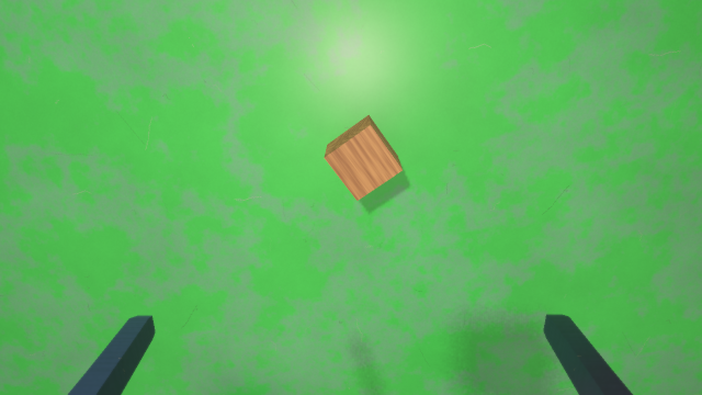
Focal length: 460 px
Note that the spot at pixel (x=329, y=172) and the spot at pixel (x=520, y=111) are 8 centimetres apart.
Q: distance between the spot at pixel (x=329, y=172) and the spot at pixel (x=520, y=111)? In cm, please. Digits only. 8
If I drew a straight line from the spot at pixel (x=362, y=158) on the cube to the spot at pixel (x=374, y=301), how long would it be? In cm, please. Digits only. 7.7
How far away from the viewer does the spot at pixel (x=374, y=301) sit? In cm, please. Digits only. 21.1
